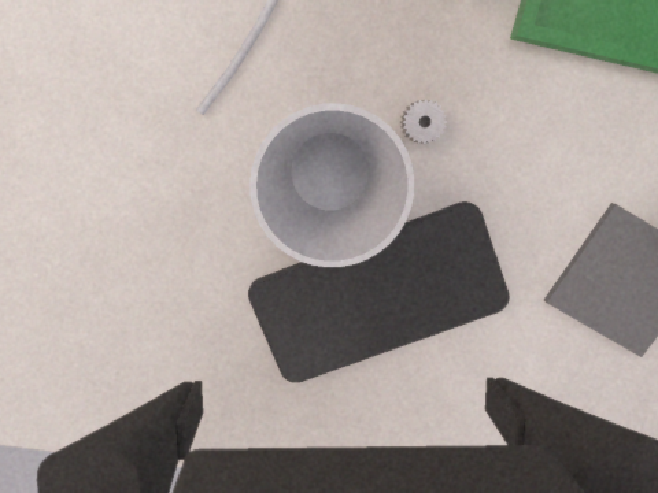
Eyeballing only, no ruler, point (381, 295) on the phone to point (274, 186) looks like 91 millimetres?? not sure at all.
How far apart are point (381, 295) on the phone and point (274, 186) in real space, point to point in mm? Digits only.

103

